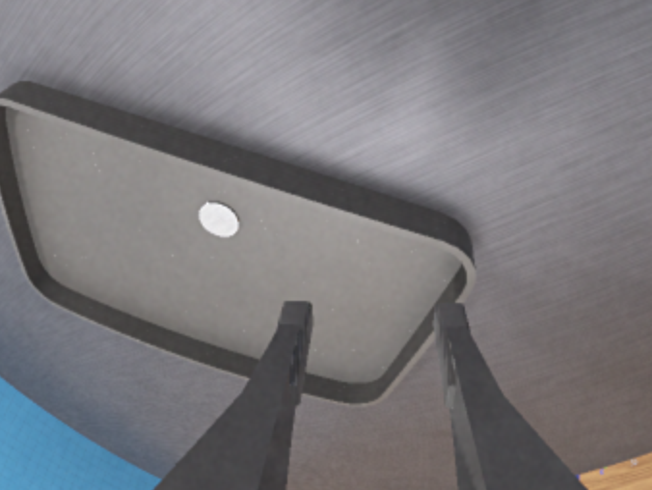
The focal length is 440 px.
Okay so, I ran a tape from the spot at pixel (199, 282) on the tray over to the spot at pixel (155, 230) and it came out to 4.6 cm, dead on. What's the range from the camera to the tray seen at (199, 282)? 27.5 cm.
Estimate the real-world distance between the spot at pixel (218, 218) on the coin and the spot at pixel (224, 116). 5.9 cm.
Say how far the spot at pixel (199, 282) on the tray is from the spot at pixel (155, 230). 4.6 cm.
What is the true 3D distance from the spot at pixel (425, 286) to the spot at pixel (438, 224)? 5.3 cm.
